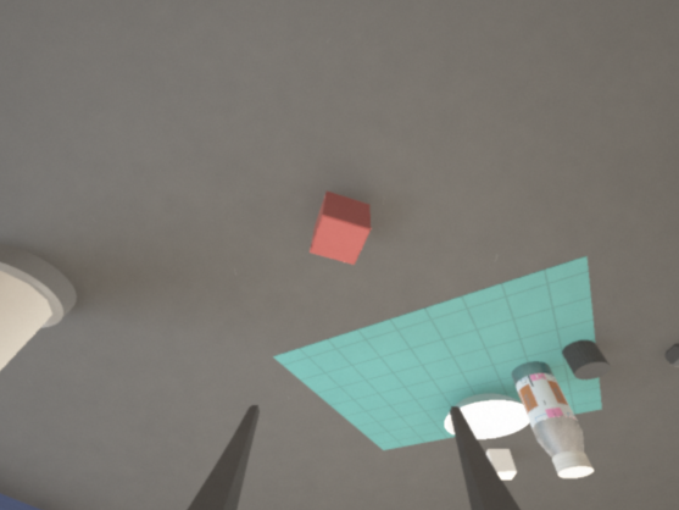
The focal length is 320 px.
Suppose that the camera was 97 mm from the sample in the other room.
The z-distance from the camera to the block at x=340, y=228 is 215 mm.
